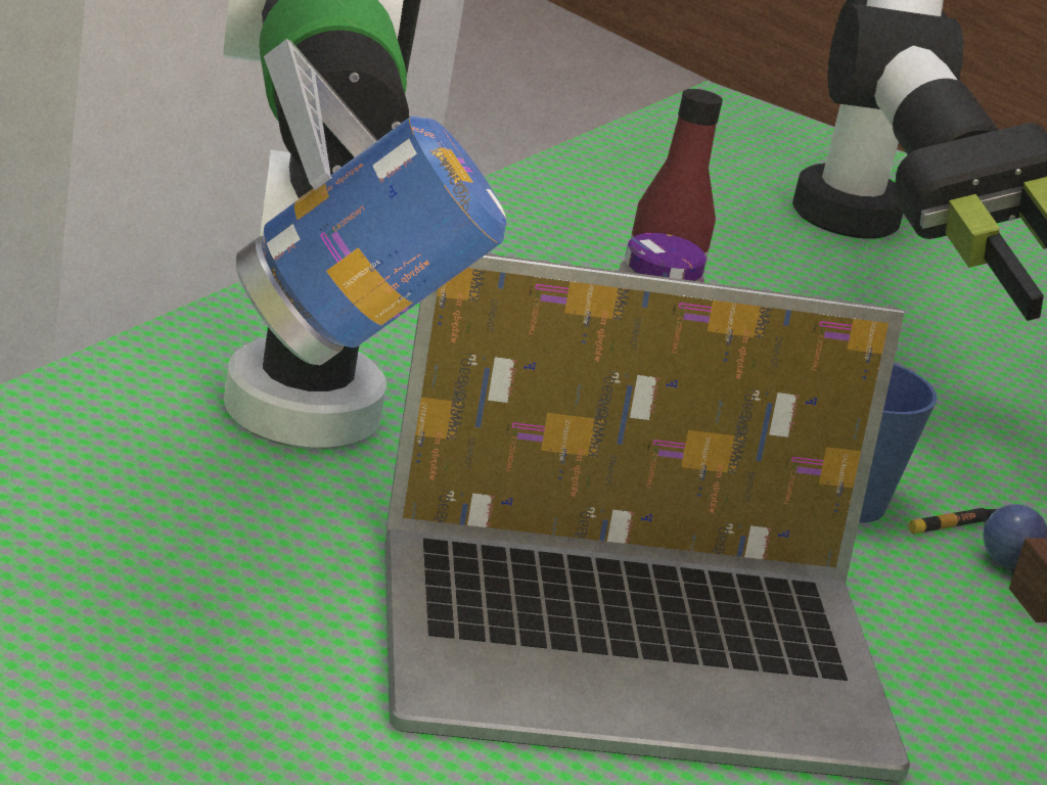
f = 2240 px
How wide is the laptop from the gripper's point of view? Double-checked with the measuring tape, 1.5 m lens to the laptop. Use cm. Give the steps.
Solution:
Distance ≈ 150.0 cm (given)
Opposite edges: (392, 487), (856, 534)
Apparent span = √((856 − 392)² + (534 − 487)²) = 466 px
Actual span = distance × apparent span ÷ focal length = 150.0 × 466 ÷ 2240 = 31.2 cm
